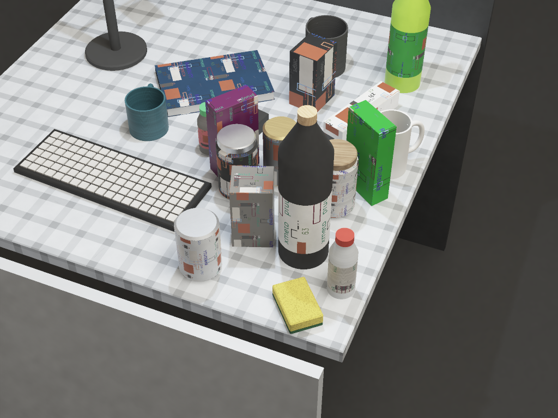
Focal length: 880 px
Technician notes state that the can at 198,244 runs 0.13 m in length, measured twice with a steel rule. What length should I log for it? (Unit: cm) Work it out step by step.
Real size = 13.0 cm (from the question)
Answer: 13.0 cm
